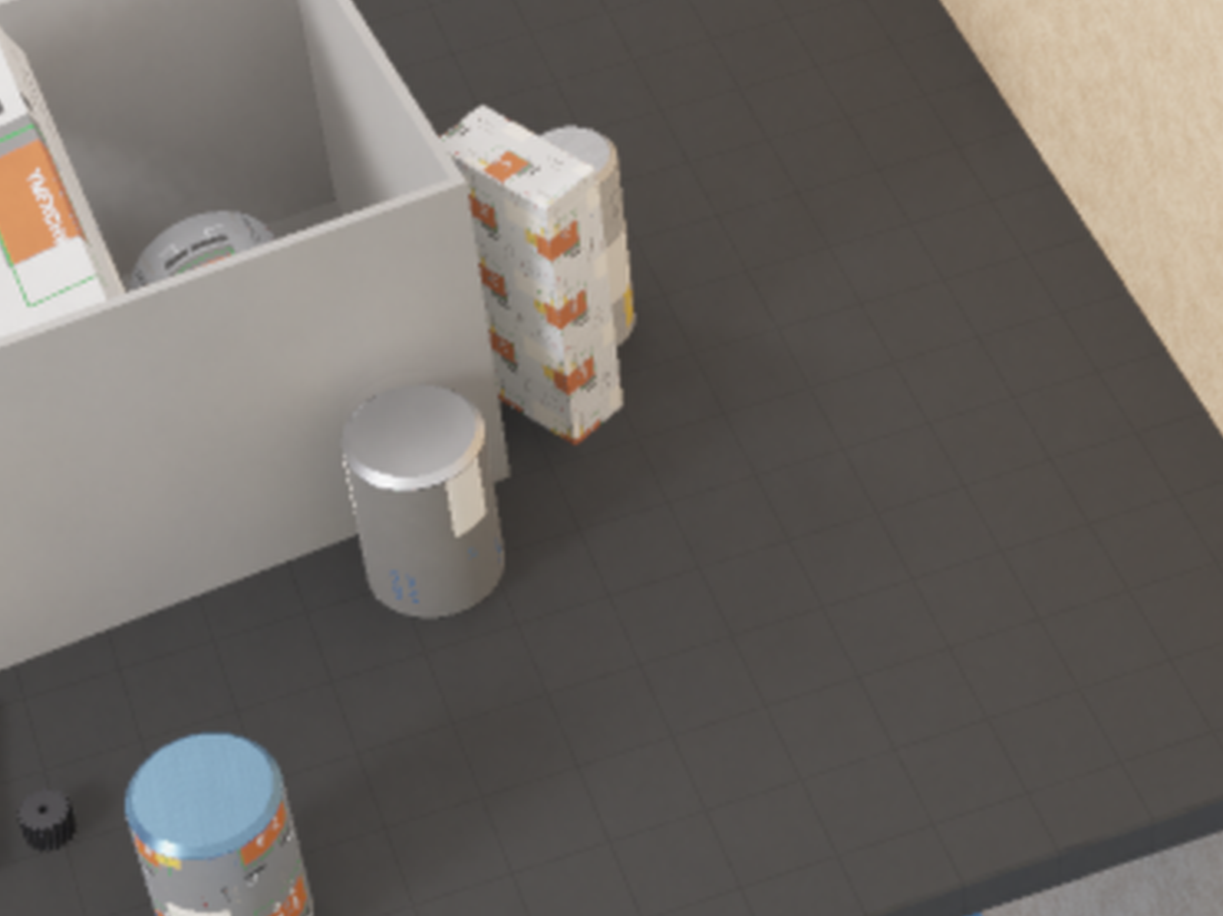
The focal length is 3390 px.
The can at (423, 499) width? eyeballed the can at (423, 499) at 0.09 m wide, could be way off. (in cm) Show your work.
Depth ≈ 174.8 cm
Edges: (356, 513), (493, 490)
Size in pixels = √((493 − 356)² + (513 − 490)²) = 139 px
True size = depth × size in pixels ÷ focal length = 174.8 × 139 ÷ 3390 = 7.2 cm
